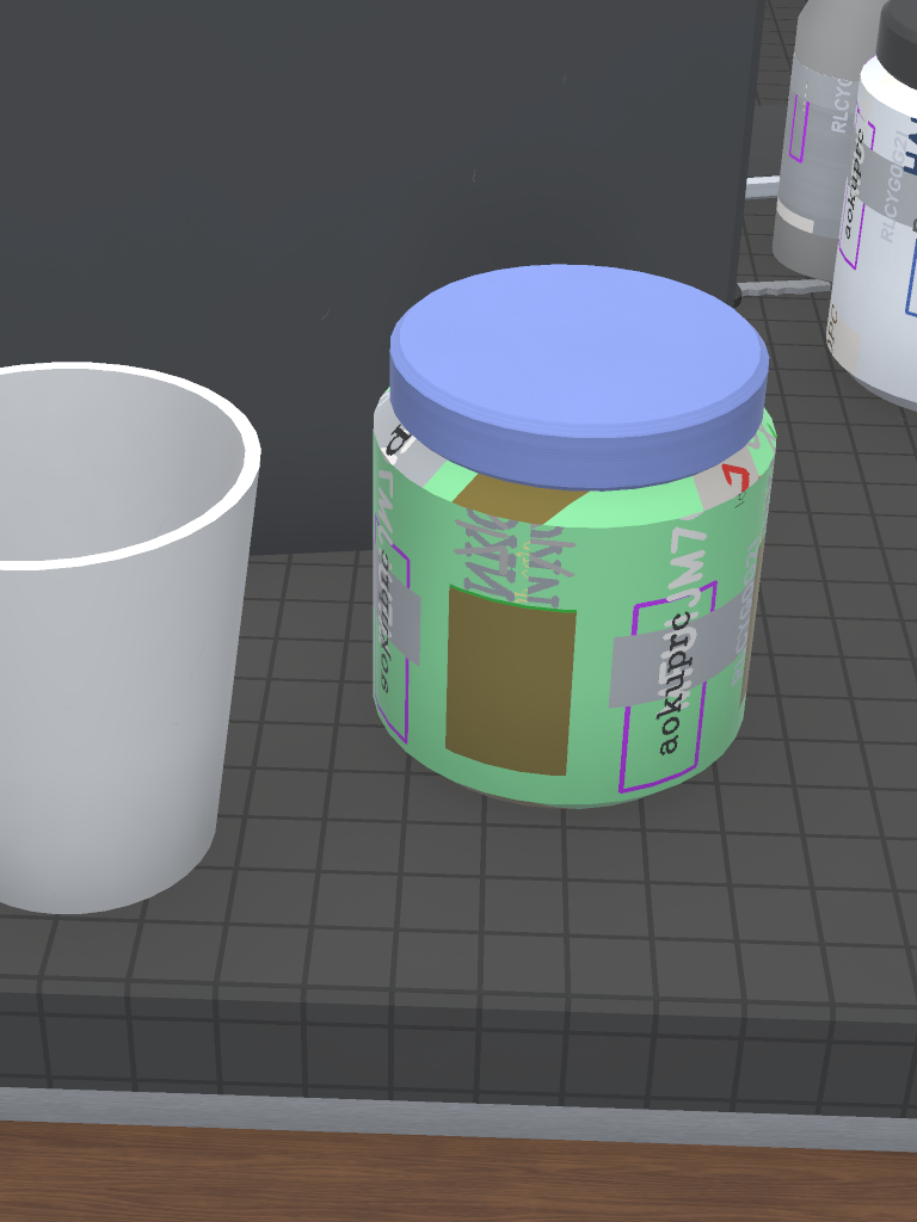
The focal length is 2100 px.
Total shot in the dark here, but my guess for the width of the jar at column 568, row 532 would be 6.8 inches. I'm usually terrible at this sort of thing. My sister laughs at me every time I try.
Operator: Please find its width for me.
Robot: approx. 3.2 inches
